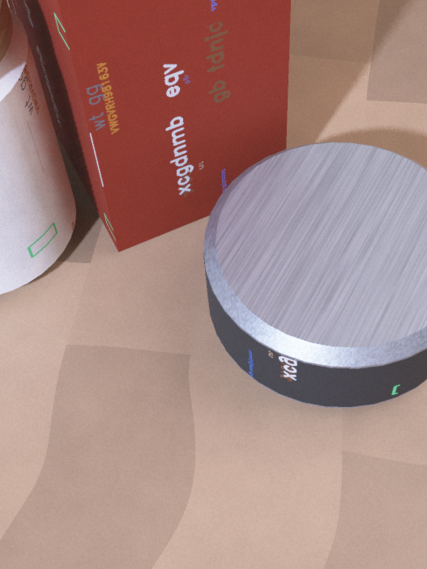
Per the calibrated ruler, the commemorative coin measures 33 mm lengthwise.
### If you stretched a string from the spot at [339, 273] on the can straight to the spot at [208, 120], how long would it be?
65 mm.

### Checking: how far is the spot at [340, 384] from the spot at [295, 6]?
194 mm.

